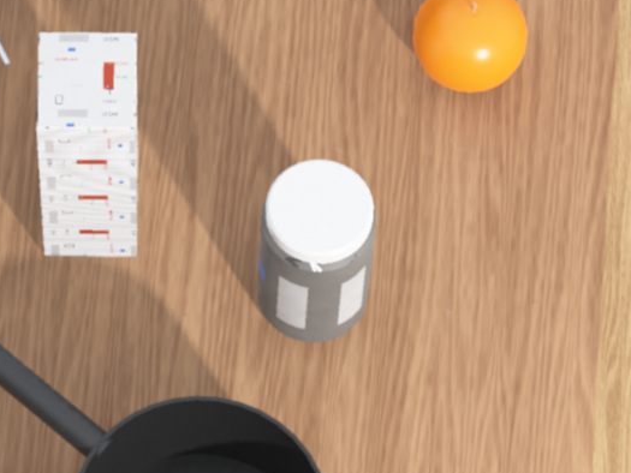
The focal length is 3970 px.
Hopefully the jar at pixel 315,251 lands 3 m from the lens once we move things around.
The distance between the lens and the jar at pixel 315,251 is 2.6 m.
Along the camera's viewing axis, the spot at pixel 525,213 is 2.8 m out.
